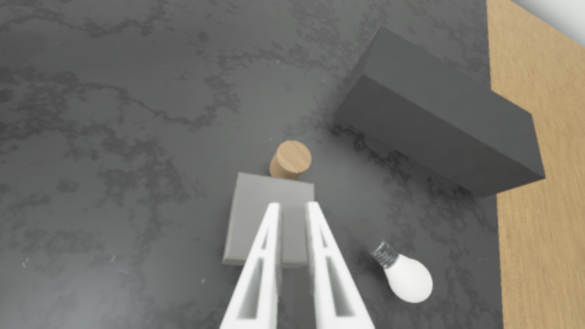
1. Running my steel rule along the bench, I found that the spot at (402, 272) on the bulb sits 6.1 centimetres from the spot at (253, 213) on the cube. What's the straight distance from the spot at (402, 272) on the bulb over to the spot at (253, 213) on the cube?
6.1 centimetres
